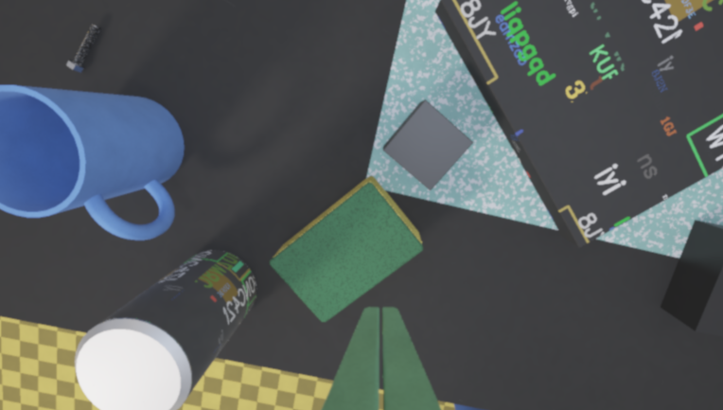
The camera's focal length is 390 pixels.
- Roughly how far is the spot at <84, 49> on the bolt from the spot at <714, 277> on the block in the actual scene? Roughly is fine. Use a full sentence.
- From the spot at <84, 49> on the bolt to the spot at <714, 277> on the block it is 0.49 m.
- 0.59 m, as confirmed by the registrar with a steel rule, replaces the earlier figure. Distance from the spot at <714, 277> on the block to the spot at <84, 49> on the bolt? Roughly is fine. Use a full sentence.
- From the spot at <84, 49> on the bolt to the spot at <714, 277> on the block it is 0.59 m.
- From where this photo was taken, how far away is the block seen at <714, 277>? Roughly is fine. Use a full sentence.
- The distance between the lens and the block seen at <714, 277> is 0.33 m.
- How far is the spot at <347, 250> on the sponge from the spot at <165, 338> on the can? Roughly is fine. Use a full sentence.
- Between the spot at <347, 250> on the sponge and the spot at <165, 338> on the can, the distance is 0.15 m.
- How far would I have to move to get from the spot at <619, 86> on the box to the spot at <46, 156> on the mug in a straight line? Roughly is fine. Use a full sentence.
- From the spot at <619, 86> on the box to the spot at <46, 156> on the mug it is 0.46 m.
